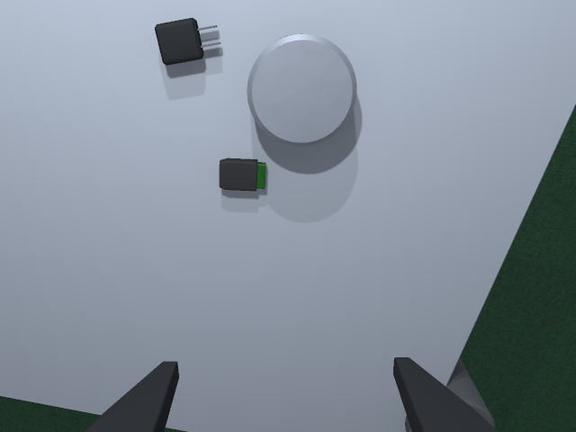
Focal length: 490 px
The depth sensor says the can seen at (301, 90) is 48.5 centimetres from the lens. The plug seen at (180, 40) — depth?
48.9 centimetres
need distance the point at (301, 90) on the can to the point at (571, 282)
191.4 centimetres
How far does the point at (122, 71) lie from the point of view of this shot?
51.8 centimetres
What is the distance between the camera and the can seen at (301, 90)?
48.5 centimetres
